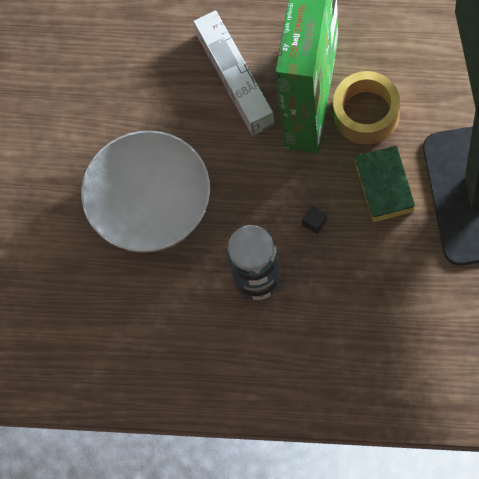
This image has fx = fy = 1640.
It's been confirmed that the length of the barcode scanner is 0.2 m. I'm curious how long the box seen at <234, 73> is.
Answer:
0.21 m
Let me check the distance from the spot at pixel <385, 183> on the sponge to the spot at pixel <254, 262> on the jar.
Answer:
0.28 m
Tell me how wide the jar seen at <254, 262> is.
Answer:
0.07 m
